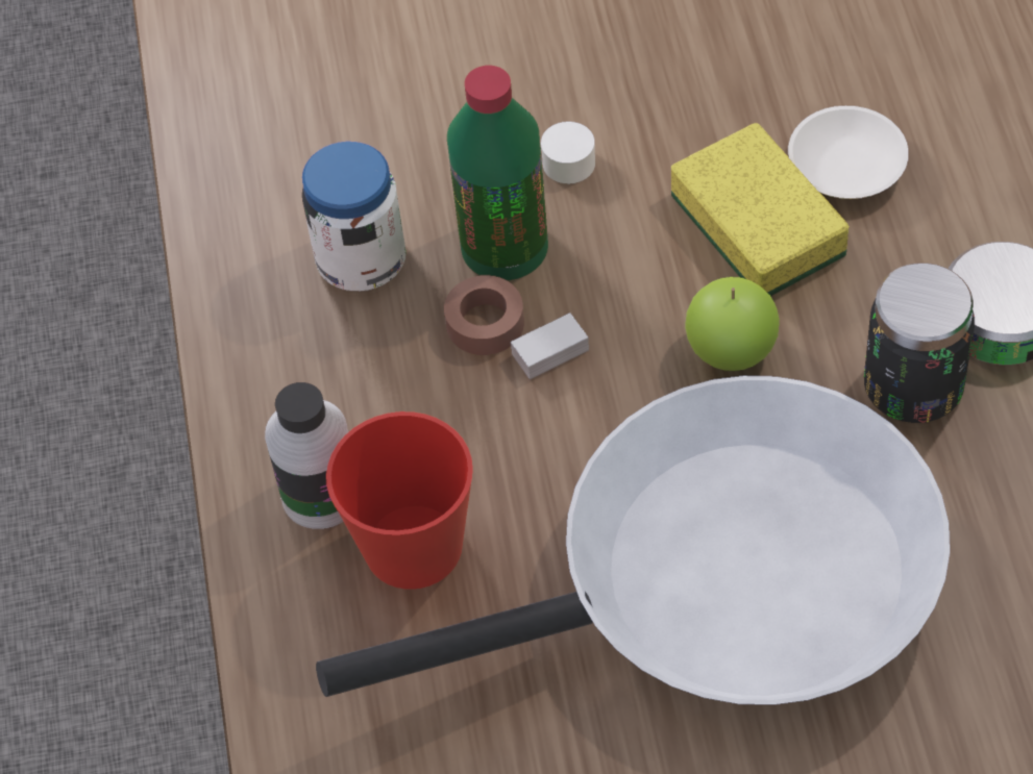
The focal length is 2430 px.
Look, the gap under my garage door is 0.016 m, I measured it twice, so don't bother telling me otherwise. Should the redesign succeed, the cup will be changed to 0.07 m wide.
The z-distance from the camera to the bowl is 1.75 m.
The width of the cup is 0.09 m.
